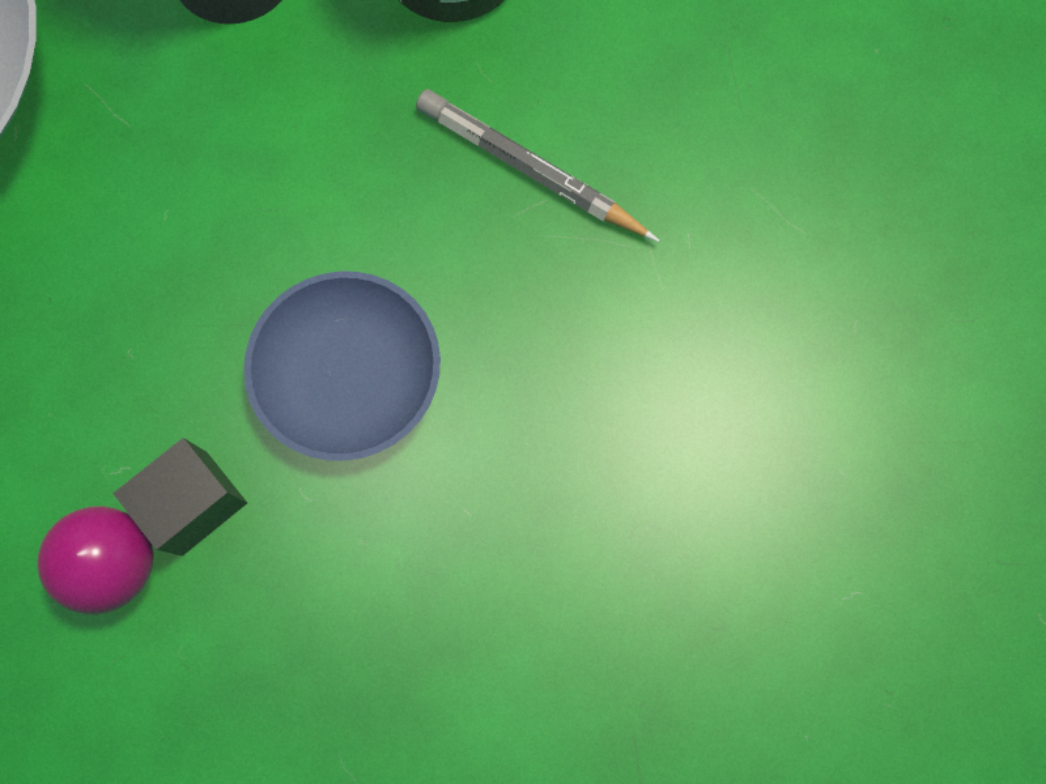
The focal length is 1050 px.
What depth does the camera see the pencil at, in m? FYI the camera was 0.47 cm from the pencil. I think there's been a mix-up: it looks like 0.47 meters, not 0.47 cm.
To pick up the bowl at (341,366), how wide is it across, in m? 0.082 meters.
